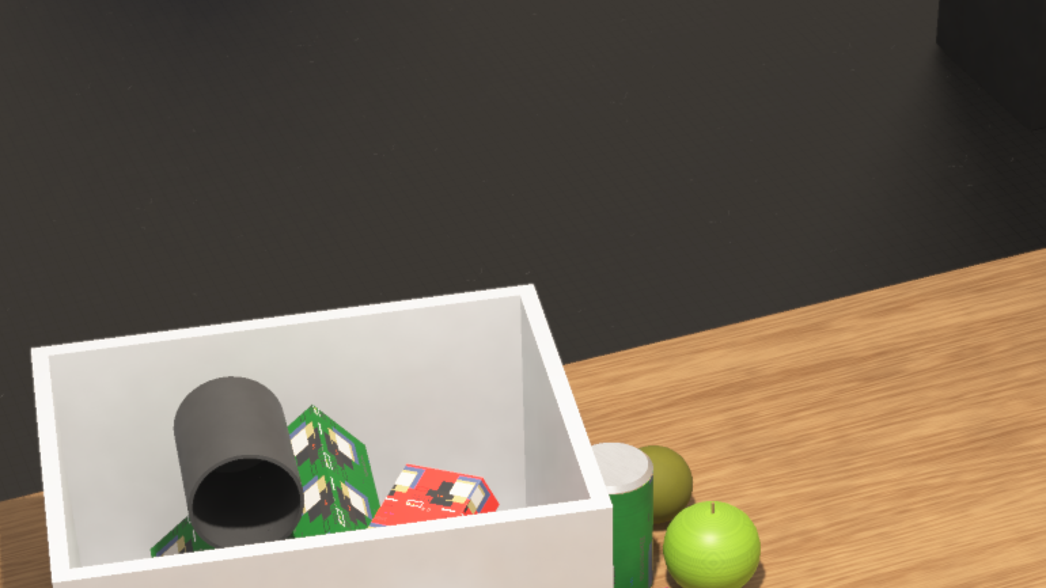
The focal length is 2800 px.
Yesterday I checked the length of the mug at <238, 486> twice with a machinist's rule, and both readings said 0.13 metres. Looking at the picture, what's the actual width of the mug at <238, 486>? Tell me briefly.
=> 0.08 metres
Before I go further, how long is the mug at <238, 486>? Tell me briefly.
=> It's 0.13 metres long.
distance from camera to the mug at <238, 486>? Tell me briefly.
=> The depth is 2.17 metres.
